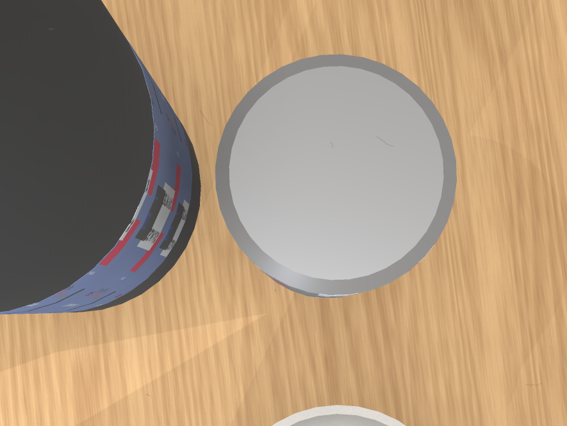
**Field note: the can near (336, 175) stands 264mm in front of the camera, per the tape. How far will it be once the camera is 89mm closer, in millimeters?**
175mm

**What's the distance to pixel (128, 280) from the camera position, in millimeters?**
about 297mm

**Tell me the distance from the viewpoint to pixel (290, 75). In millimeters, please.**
about 266mm

